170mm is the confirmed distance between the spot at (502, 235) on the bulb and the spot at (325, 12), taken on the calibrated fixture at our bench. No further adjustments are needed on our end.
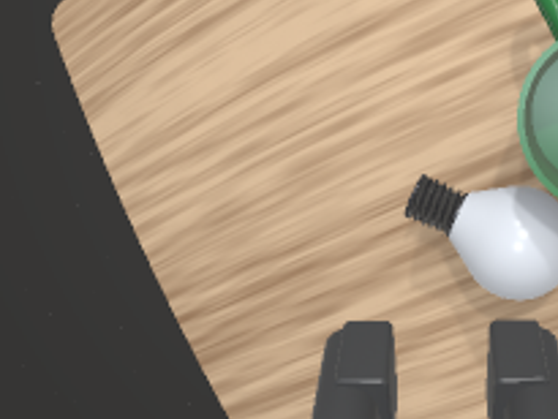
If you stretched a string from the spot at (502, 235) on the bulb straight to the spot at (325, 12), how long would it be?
170mm
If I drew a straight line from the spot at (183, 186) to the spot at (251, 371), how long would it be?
132mm
